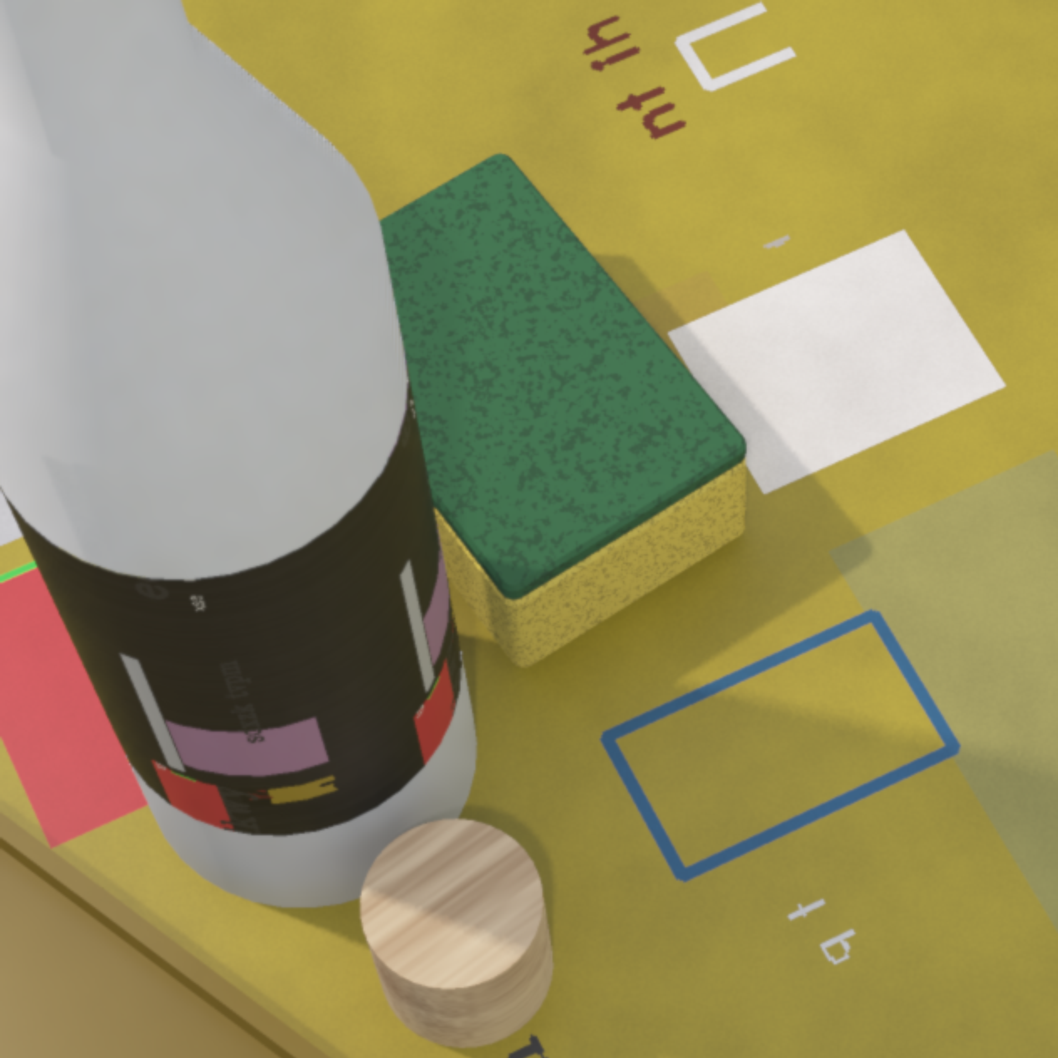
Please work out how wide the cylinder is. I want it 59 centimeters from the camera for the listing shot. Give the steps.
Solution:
Distance: about 56.8 cm
Edge pixels: (374, 961), (542, 905)
Apparent size = sqrt((542 - 374)^2 + (961 - 905)^2) = 177 px
Focal length: about 2740 px
Physical size = distance * apparent size / focal length = 56.8 * 177 / 2740 = 3.7 cm
